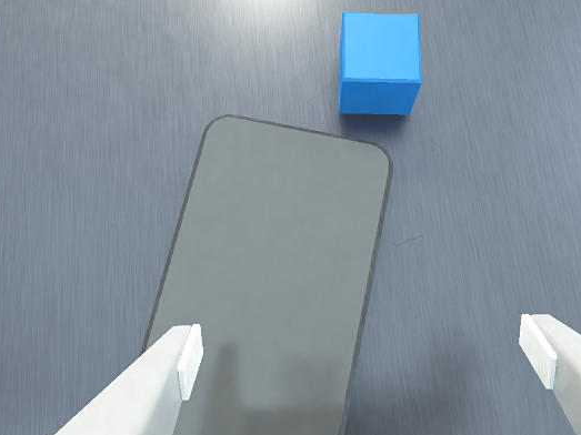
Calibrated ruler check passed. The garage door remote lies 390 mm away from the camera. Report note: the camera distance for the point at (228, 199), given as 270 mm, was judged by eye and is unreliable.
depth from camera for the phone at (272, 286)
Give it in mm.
206 mm.
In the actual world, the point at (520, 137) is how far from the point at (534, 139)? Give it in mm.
6 mm.
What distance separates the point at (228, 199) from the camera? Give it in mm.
215 mm.
